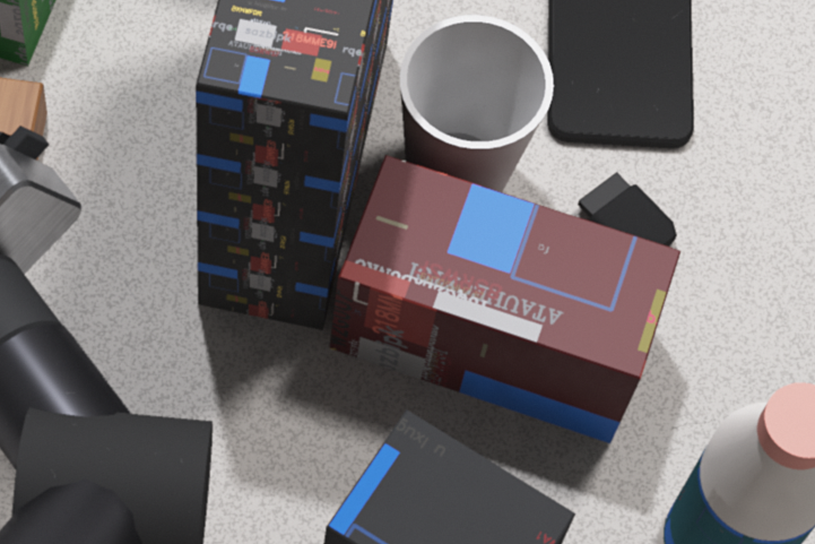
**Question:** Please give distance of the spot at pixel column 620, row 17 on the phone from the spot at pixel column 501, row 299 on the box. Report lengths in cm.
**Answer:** approx 20.7 cm

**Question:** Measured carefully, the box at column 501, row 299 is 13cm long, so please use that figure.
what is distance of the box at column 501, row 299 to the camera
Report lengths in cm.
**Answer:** The depth is 92.3 cm.

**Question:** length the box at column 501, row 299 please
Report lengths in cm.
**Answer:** 13 cm, as you mentioned.

